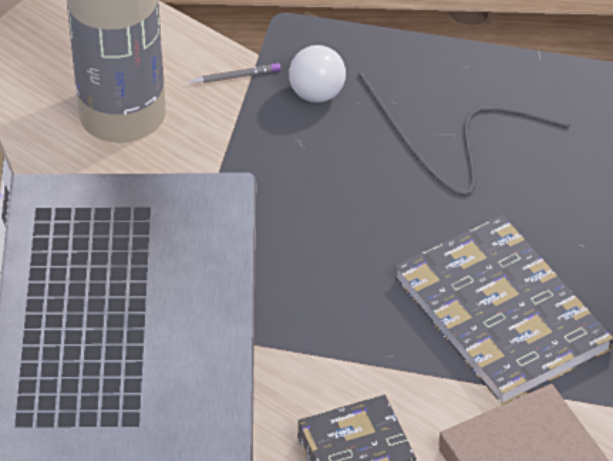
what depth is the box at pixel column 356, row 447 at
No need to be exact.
7 ft, roughly.

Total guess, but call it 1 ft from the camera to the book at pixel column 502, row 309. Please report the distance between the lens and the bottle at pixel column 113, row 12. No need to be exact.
Roughly 7 ft from the viewpoint.

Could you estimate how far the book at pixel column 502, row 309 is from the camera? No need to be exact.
It's 7 ft away.

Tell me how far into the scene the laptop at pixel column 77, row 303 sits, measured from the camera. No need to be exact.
I'd say 7 ft.

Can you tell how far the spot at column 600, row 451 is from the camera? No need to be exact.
7 ft, roughly.

